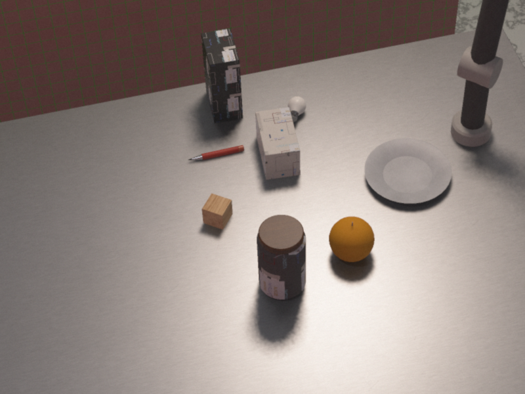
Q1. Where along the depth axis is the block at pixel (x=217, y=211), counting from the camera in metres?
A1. The depth is 2.31 m.

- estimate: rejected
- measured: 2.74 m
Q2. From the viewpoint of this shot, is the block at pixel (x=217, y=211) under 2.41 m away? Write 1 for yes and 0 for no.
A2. 0

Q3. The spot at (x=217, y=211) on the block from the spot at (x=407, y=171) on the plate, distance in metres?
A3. I get 0.46 m.

